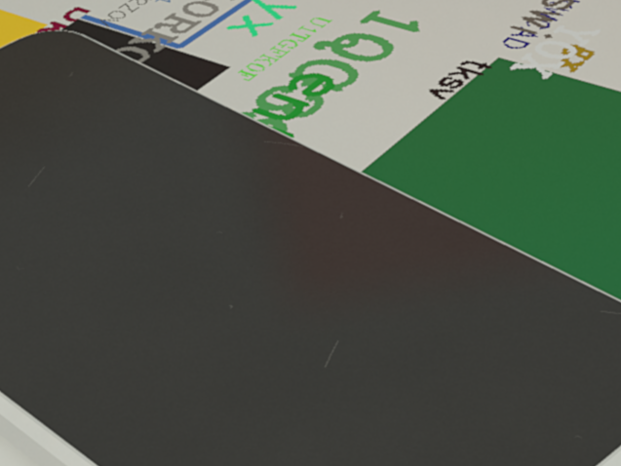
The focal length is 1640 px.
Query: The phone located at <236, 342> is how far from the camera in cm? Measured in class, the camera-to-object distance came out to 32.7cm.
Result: 32.7
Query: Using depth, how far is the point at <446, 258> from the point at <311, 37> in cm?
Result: 12.4
